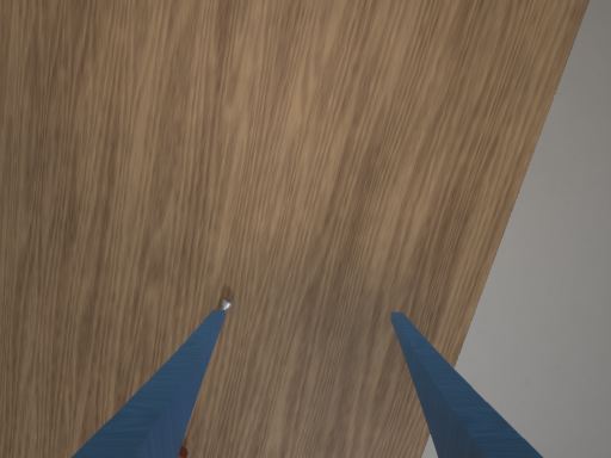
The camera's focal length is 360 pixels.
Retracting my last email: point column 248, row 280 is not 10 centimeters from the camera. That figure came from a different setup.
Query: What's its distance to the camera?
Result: About 36.2 centimeters.
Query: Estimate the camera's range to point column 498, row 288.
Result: I'd say 131.7 centimeters.
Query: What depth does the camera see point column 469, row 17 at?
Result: Close to 30.8 centimeters.
